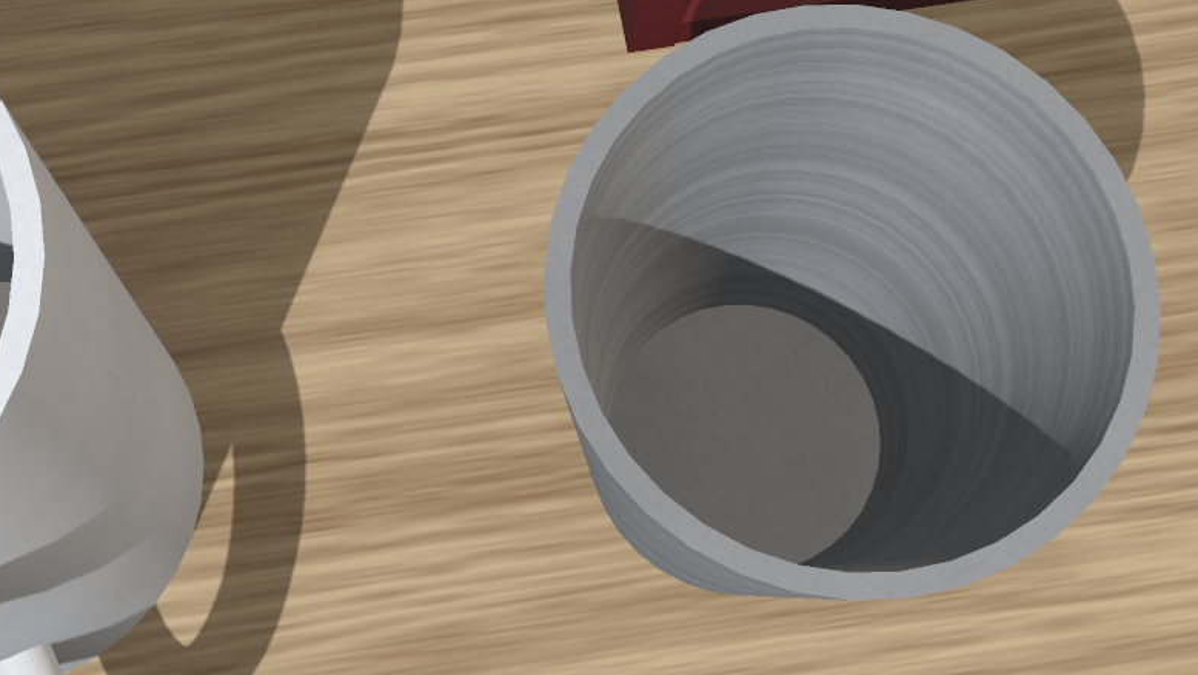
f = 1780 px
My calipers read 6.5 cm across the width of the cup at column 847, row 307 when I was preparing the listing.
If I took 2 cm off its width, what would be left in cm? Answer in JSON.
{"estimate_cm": 4.5}
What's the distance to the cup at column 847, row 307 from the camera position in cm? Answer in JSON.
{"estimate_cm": 25.6}
